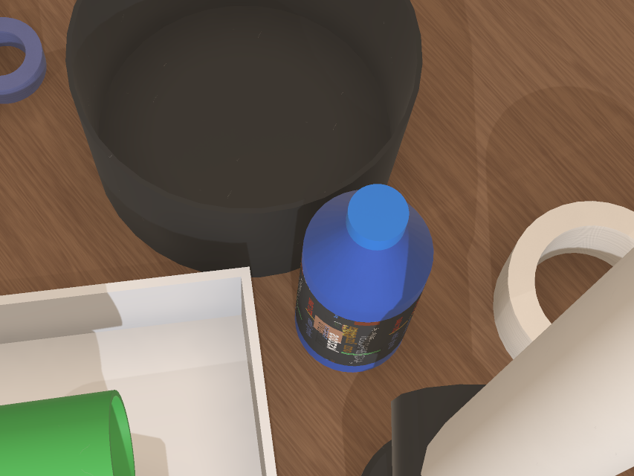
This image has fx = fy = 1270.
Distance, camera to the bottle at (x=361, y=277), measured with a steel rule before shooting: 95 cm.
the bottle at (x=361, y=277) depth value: 95 cm
